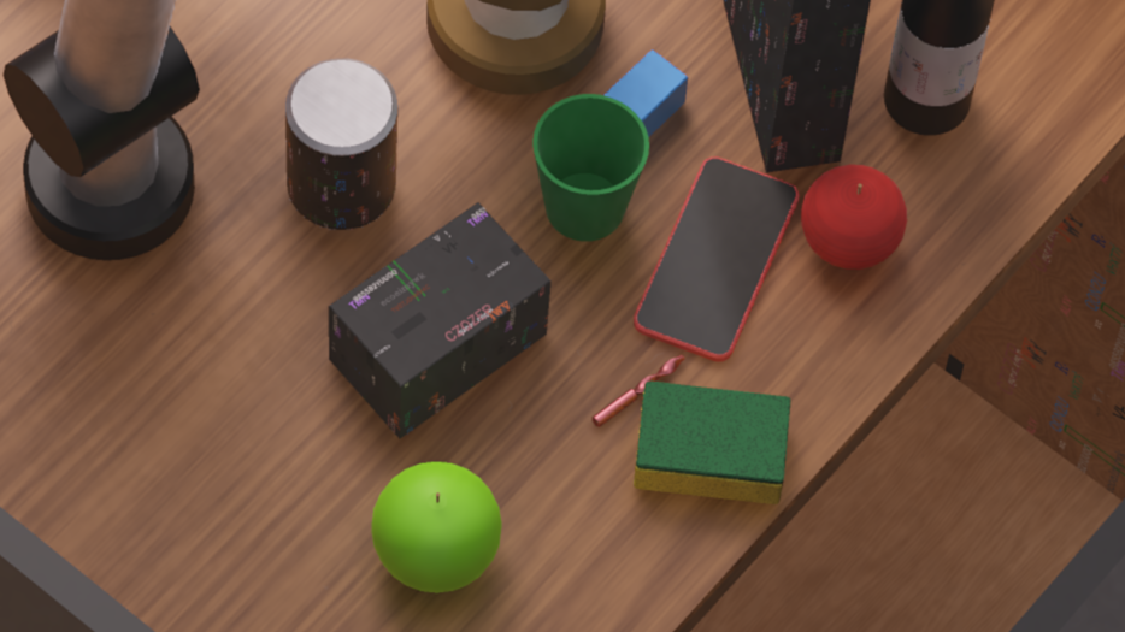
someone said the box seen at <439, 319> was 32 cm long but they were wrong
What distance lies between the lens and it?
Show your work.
Actual size ≈ 14.3 cm
Edges: (350, 382), (526, 256)
Size in pixels = √((526 - 350)² + (382 - 256)²) = 216 px
Focal length ≈ 4720 px
Depth = focal length × actual size / size in pixels = 4720 × 14.3 / 216 = 312.5 cm
